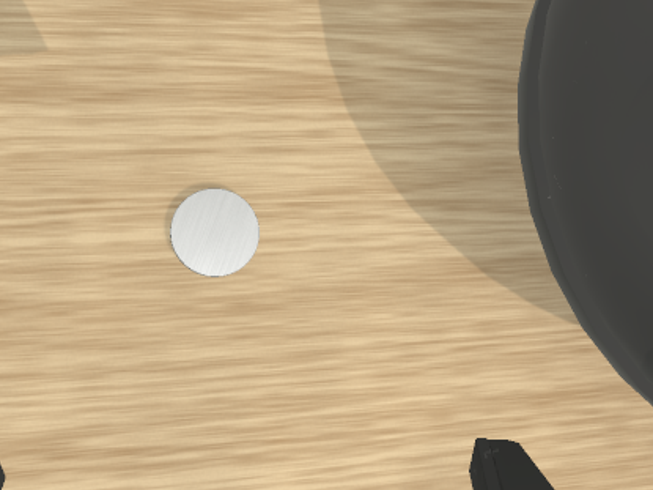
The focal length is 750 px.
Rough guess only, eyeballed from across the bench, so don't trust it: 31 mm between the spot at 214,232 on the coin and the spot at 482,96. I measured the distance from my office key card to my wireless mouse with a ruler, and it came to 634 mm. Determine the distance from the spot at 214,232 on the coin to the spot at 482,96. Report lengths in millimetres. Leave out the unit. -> 91
